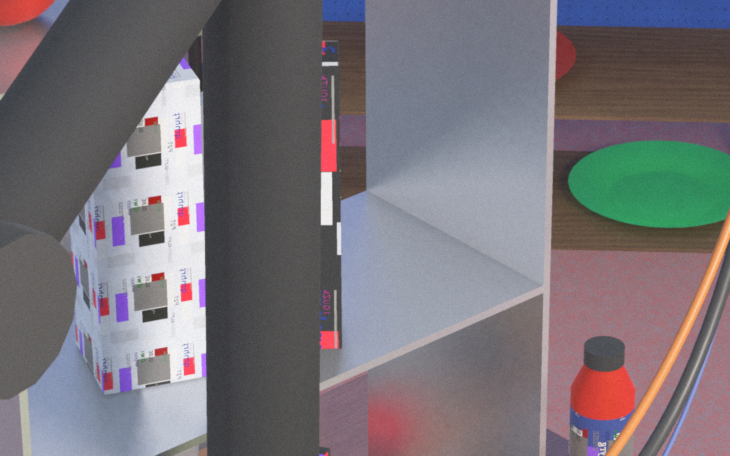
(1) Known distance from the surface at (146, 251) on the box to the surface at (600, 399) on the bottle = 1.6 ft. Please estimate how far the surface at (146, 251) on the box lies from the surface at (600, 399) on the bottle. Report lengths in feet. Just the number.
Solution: 1.6
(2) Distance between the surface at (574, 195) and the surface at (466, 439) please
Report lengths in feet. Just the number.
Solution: 6.6
